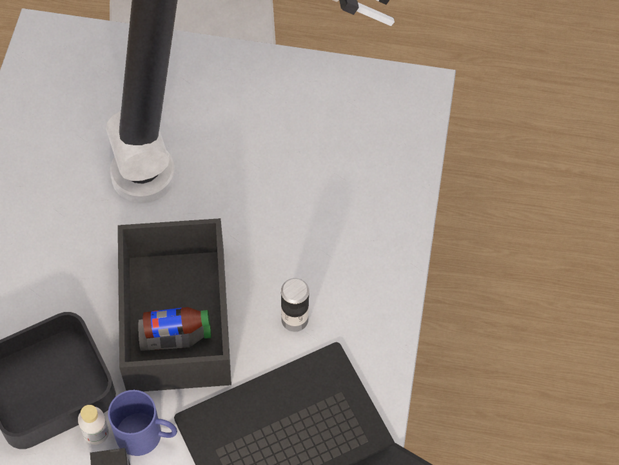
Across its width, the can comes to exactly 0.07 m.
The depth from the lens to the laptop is 3.32 m.
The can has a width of 0.07 m.
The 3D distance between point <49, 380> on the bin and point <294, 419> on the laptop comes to 0.65 m.
